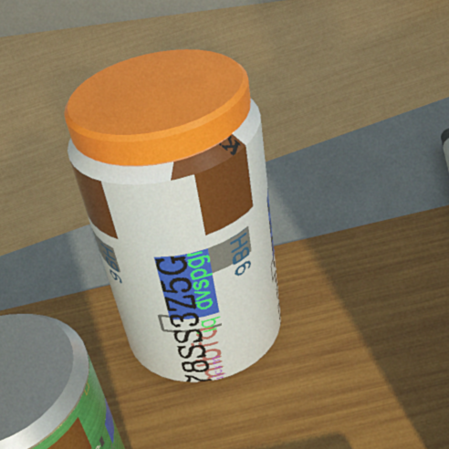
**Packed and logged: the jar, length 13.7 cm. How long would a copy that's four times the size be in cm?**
That would be 54.8 centimetres.

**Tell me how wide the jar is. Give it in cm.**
6.9 centimetres

